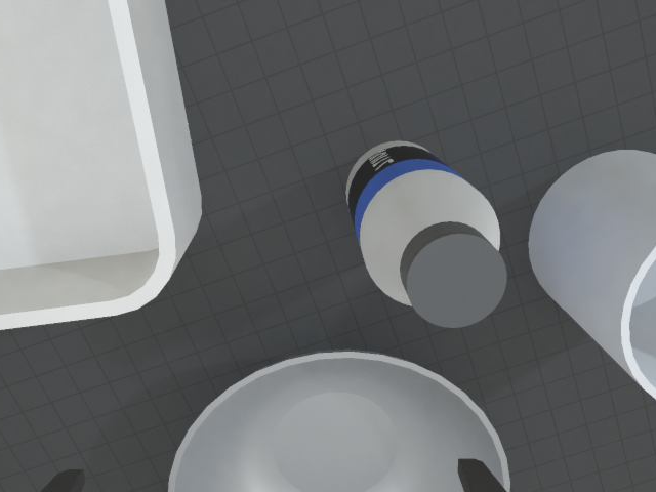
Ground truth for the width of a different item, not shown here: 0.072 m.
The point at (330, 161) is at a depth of 0.29 m.
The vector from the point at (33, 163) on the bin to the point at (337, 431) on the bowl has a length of 0.2 m.
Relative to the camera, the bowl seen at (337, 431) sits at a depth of 0.33 m.
